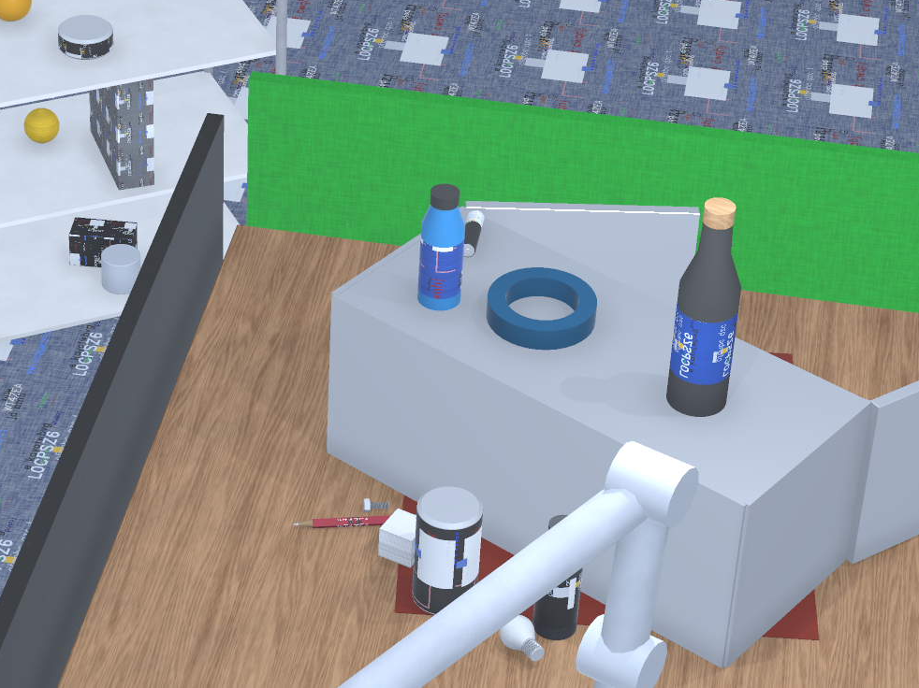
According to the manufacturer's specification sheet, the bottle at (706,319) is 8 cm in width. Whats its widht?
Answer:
8 cm.
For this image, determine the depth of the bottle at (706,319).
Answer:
387 cm.
